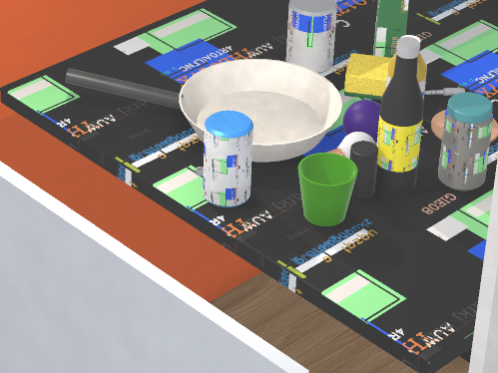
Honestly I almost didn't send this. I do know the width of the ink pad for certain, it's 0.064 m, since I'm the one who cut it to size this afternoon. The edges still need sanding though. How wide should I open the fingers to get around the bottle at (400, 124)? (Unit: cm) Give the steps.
Depth ≈ 239.6 cm
Endpoints: (379, 114), (422, 118)
Apparent size = sqrt((422 - 379)^2 + (118 - 114)^2) = 43 px
Focal length ≈ 1740 px
Actual size = depth * apparent size / focal length = 239.6 * 43 / 1740 = 5.9 cm
